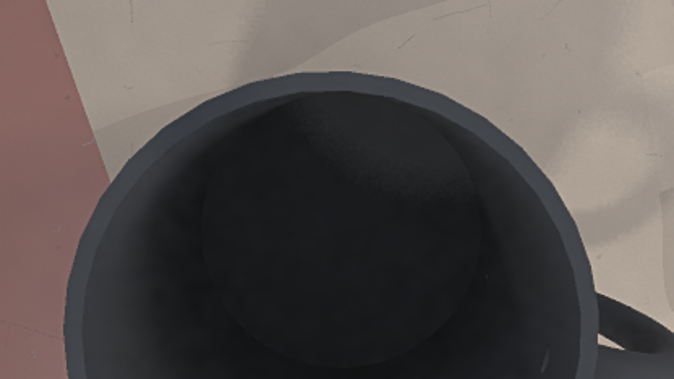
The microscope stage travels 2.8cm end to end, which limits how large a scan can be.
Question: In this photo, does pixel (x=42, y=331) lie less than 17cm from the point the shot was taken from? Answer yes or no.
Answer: no

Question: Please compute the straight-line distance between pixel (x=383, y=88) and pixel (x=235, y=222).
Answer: approx. 11.9cm

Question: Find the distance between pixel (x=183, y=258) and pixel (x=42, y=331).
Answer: approx. 6.5cm

